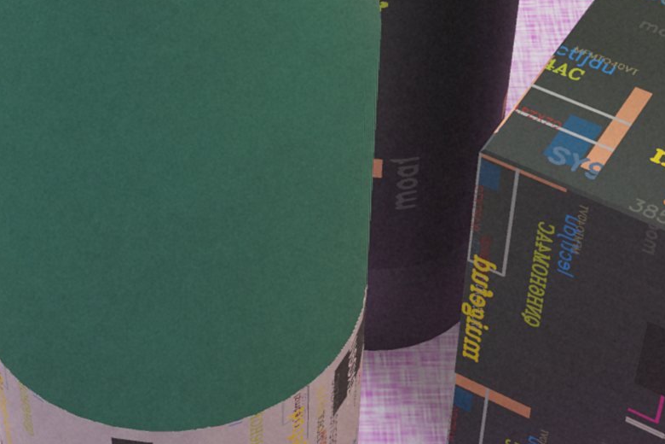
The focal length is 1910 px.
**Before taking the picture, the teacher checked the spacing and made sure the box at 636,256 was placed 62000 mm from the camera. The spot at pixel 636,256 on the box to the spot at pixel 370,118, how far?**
About 92 mm apart.

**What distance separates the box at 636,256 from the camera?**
It looks closer to 440 mm, so I'd double-check that 62000 mm.

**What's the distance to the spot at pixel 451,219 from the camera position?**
The spot at pixel 451,219 sits about 577 mm away.

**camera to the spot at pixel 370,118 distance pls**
Roughly 378 mm.

